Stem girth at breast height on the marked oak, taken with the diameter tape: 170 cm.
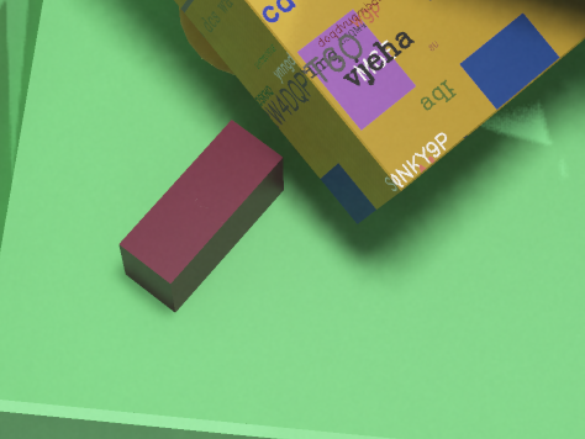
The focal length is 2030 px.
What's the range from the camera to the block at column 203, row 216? Somewhere near 99.6 cm.
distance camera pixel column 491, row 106 Its depth is about 95.2 cm.
